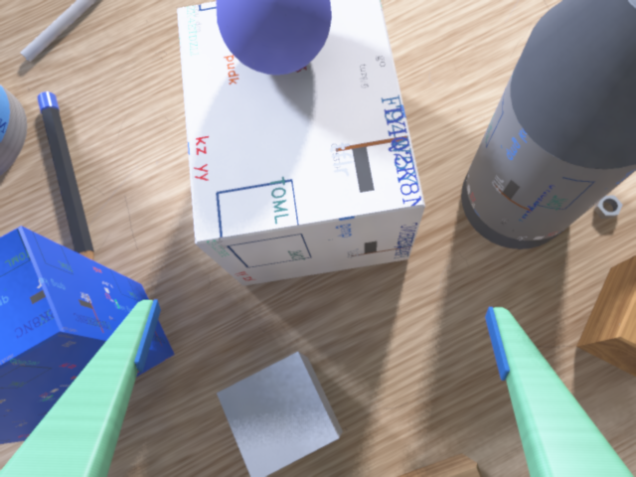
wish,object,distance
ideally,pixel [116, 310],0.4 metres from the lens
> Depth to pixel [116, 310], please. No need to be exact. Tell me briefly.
Looks like 0.21 metres.
